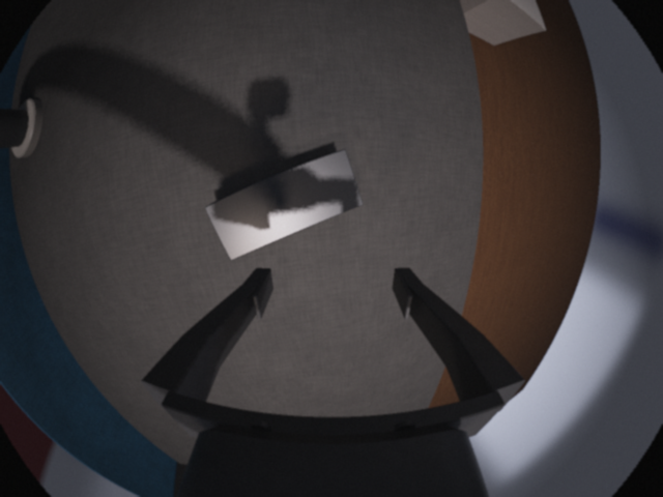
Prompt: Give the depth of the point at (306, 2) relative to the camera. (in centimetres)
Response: 16 cm

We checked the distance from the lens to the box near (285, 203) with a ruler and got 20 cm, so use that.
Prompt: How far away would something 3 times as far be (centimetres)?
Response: 60 cm

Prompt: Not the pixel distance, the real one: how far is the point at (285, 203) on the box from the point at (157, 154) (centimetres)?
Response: 16.1 cm

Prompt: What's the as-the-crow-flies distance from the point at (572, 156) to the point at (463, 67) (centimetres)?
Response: 266.7 cm

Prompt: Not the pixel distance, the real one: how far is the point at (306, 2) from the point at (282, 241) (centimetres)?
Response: 29.8 cm

